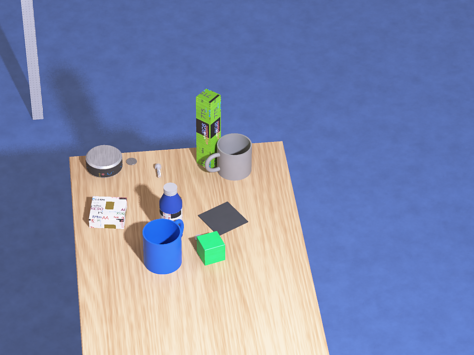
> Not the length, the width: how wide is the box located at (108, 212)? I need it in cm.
8 centimeters.
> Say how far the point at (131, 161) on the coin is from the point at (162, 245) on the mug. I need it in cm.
39 centimeters.
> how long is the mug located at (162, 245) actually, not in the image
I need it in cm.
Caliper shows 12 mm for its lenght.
I think there's been a mix-up: it looks like 12 centimeters, not 12 mm.
